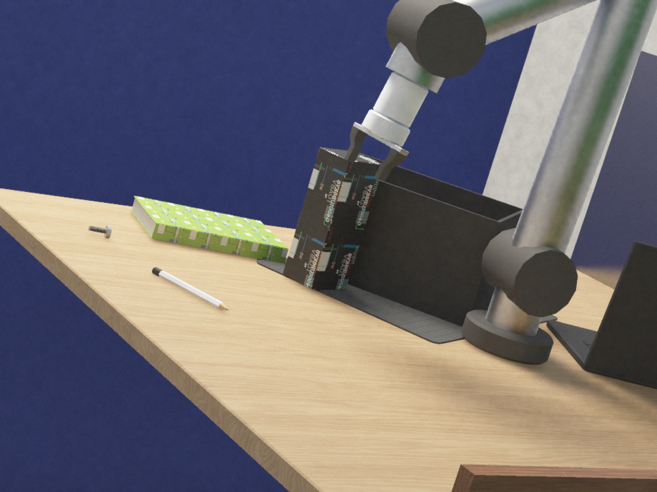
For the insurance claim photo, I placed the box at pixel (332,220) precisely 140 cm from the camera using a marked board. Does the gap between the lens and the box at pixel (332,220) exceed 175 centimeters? no
